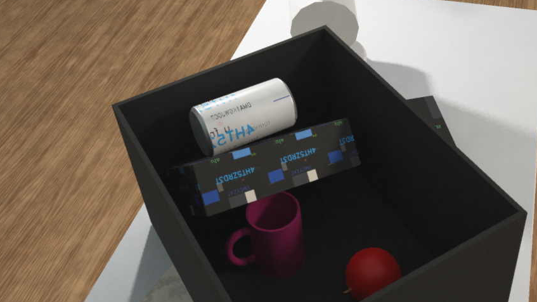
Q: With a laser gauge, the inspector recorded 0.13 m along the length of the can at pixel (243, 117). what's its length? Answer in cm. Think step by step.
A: Real size ≈ 13.0 cm (from the question)
No estimate is needed, so the answer is 13.0 cm.
